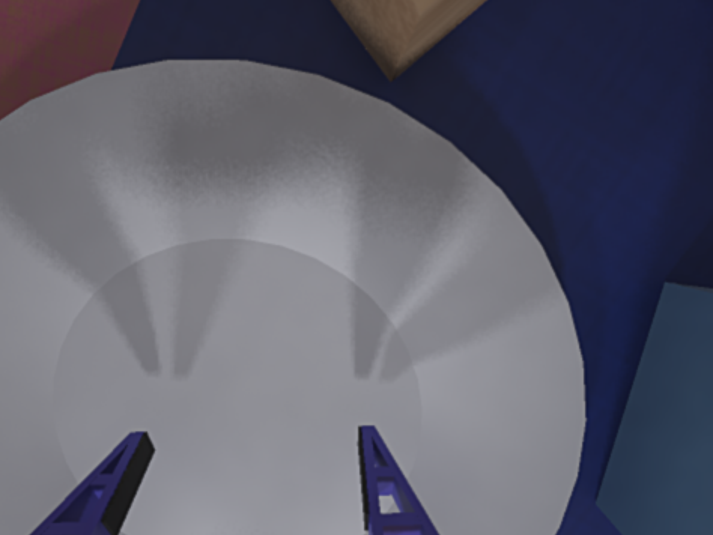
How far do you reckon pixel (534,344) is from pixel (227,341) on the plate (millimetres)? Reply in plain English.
Going straight from pixel (227,341) on the plate to pixel (534,344) covers 99 mm.

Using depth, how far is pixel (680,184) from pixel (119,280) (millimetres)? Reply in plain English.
The 3D distance between pixel (680,184) and pixel (119,280) comes to 185 mm.

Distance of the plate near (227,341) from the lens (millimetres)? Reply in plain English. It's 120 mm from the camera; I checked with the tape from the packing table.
The range from the camera to the plate near (227,341) is 120 mm.

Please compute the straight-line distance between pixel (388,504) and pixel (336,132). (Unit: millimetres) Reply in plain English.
The straight-line distance between pixel (388,504) and pixel (336,132) is 136 mm.

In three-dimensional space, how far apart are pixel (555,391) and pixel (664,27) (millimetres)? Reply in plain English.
A straight line from pixel (555,391) to pixel (664,27) would be 119 mm long.

